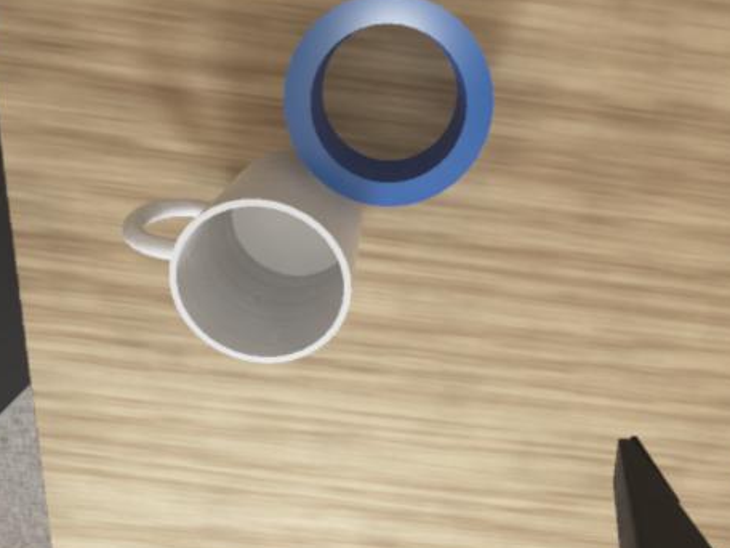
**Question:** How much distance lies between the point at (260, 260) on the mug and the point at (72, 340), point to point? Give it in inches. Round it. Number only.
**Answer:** 6

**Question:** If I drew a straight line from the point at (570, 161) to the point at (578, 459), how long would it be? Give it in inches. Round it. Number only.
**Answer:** 9

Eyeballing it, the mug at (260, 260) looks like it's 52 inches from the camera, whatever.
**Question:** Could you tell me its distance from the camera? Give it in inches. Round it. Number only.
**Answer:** 14

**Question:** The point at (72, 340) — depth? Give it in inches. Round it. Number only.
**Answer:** 15

